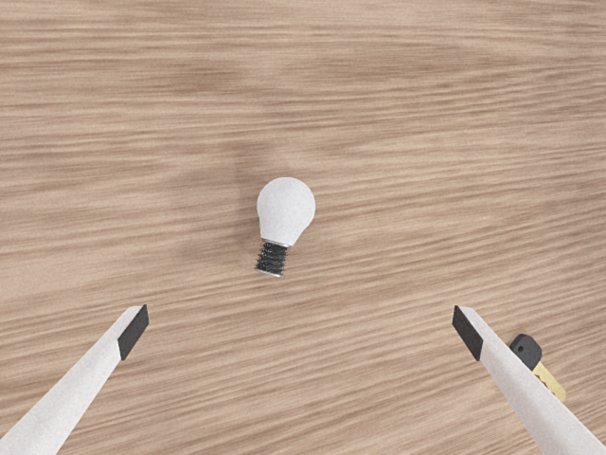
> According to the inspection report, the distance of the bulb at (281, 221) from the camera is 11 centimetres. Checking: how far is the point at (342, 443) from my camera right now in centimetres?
13.7
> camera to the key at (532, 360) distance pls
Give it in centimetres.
15.9
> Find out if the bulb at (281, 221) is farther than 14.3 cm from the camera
nope
